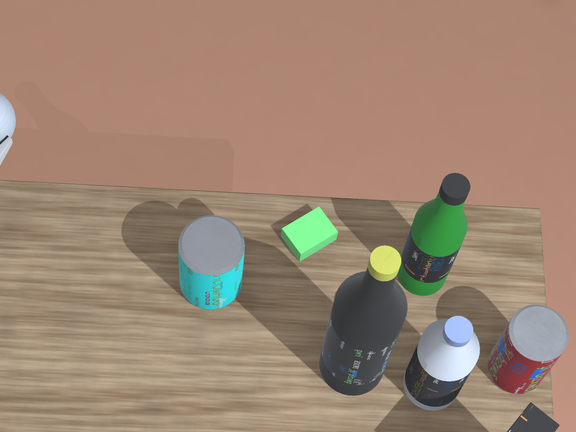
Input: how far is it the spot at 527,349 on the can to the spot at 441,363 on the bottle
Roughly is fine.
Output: 0.1 m
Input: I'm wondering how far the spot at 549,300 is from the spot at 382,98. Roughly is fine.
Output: 0.6 m
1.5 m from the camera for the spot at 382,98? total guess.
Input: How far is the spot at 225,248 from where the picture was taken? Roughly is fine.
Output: 1.4 m
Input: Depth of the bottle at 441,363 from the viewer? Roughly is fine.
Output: 1.4 m
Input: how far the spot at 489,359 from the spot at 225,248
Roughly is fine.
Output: 0.3 m
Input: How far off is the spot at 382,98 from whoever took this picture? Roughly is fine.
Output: 2.8 m
